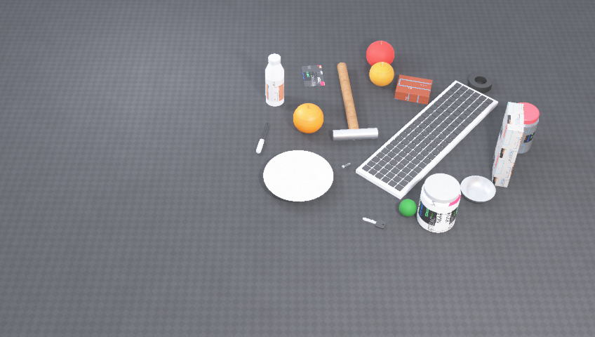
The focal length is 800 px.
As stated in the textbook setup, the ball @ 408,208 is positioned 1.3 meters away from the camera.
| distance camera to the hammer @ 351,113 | 1.47 meters. |
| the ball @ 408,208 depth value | 1.3 meters. |
